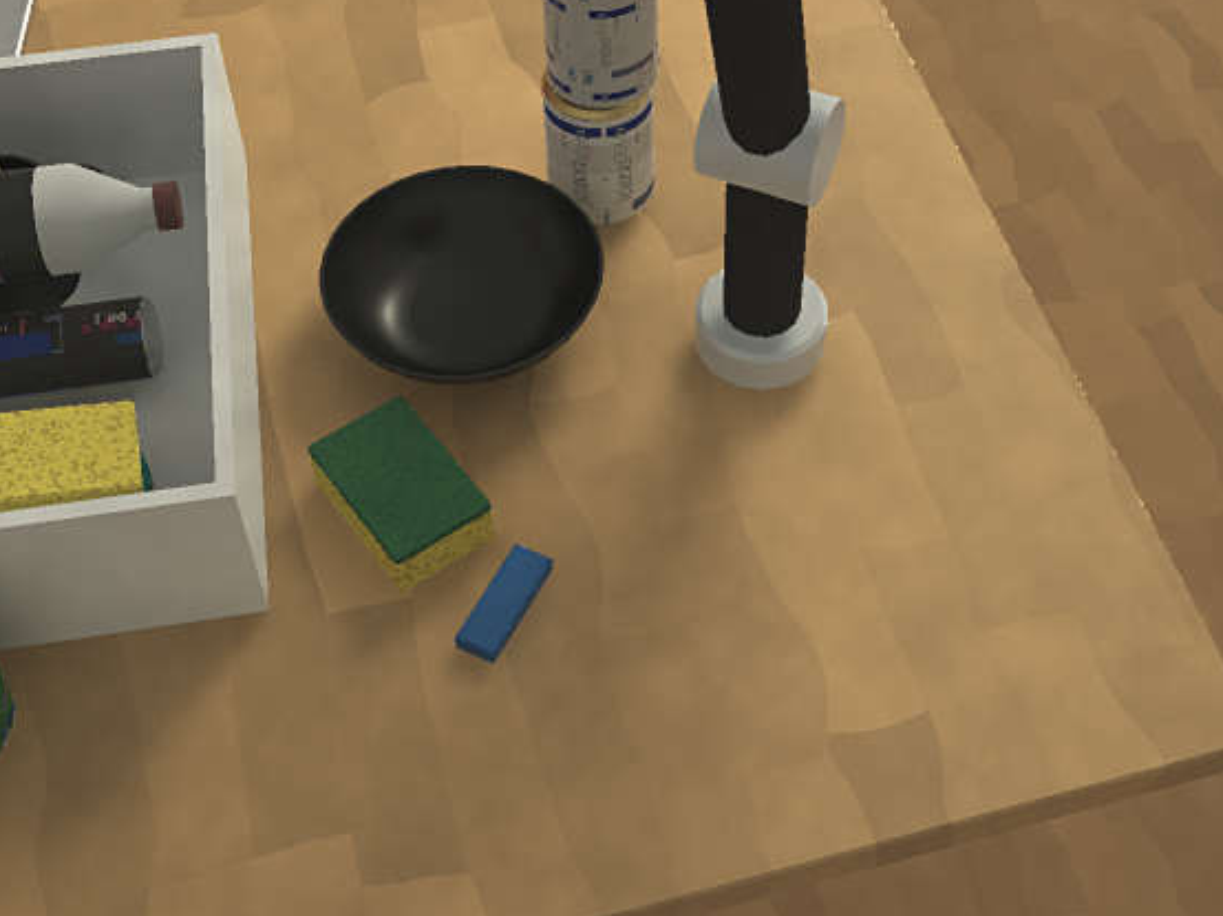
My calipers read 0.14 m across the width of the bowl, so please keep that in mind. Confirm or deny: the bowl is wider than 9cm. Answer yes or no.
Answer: yes
